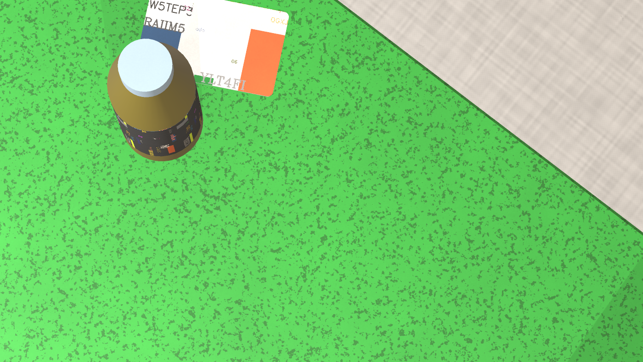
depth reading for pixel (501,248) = 5 feet.
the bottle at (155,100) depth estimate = 4 feet.
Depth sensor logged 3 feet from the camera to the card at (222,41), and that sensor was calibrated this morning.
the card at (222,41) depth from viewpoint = 3 feet.
